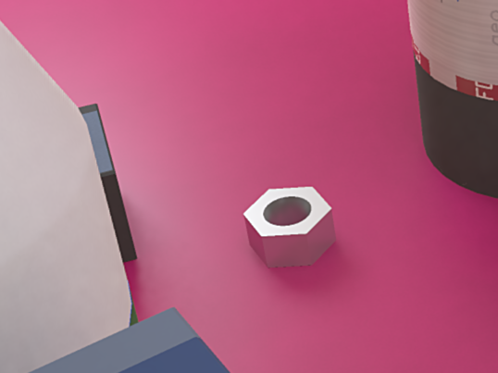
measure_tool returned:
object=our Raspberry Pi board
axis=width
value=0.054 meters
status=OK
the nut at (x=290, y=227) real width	0.029 meters.
